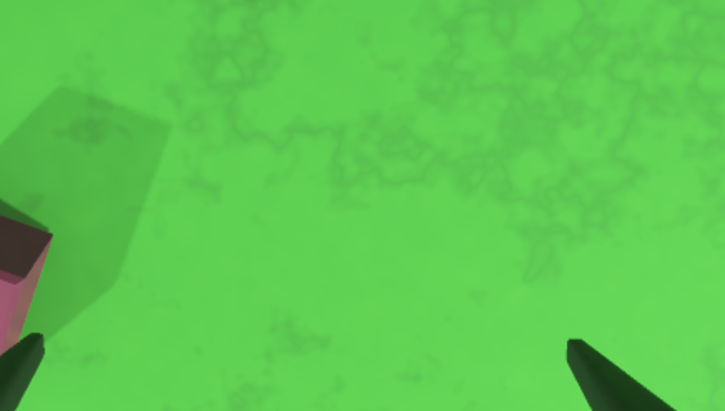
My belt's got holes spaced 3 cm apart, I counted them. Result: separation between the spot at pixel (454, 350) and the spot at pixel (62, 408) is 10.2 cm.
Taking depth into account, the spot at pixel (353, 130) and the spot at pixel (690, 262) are 8.8 cm apart.
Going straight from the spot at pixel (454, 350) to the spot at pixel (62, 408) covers 10.2 cm.
